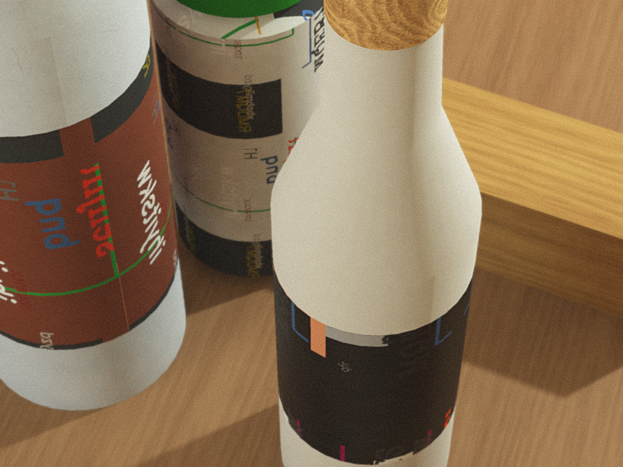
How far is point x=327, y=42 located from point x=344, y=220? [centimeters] 5.2 cm
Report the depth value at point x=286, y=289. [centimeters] 43.1 cm
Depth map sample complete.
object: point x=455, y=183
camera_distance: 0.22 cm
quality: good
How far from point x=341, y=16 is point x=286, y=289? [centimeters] 10.5 cm
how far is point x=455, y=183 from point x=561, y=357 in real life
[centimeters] 17.3 cm
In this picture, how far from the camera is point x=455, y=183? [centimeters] About 40.2 cm, going by the photo. Is 0.22 cm a typo?
